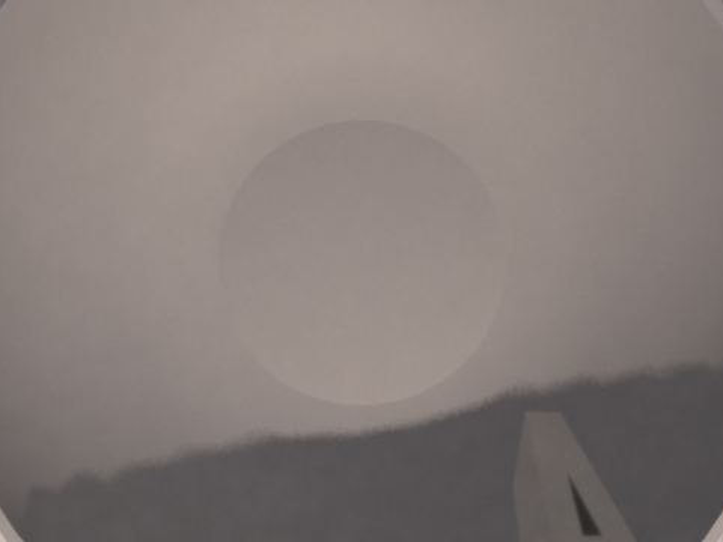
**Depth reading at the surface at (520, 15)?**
22.7 centimetres

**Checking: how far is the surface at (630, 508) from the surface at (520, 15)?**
12.4 centimetres

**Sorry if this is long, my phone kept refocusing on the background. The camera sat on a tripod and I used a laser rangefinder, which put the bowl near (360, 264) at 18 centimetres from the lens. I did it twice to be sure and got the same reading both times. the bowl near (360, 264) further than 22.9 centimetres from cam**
no

